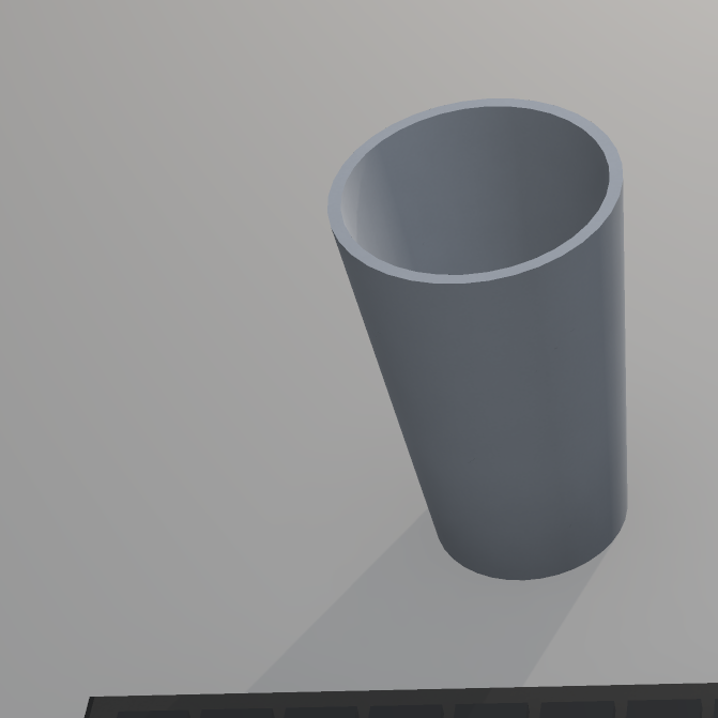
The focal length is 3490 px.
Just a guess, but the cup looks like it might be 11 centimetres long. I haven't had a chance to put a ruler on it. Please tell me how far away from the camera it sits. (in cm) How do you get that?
Actual size ≈ 11.2 cm
Edge pixels: (474, 100), (480, 574)
Size in the image = √((480 − 474)² + (574 − 100)²) = 474 px
Distance from the camera = focal length × actual size ÷ size in the image = 3490 × 11.2 ÷ 474 = 82.5 cm
